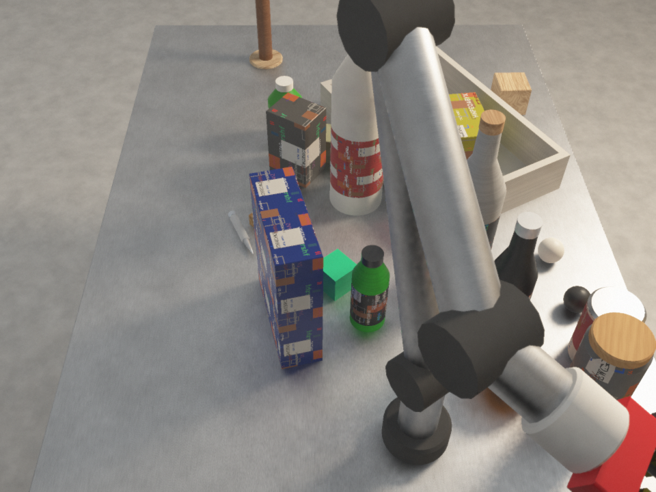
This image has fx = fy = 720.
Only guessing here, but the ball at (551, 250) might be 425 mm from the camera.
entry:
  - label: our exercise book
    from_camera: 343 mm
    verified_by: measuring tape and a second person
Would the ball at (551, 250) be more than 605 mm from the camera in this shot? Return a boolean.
True
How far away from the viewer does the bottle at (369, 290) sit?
962 mm
